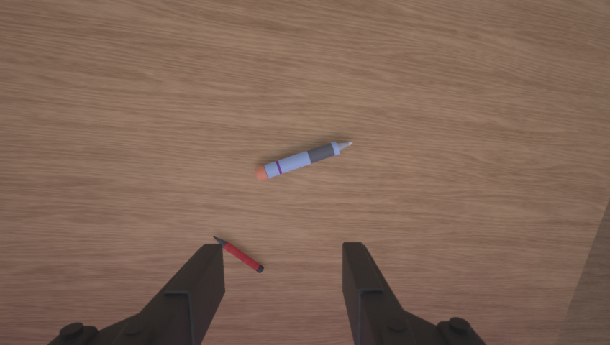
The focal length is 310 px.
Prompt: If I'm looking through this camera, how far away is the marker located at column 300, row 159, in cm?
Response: around 38.9 cm

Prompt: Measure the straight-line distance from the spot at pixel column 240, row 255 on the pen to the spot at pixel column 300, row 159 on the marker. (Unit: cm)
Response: around 15.5 cm

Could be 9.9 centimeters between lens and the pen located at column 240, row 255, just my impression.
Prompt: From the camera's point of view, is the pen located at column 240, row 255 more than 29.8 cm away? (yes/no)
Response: yes

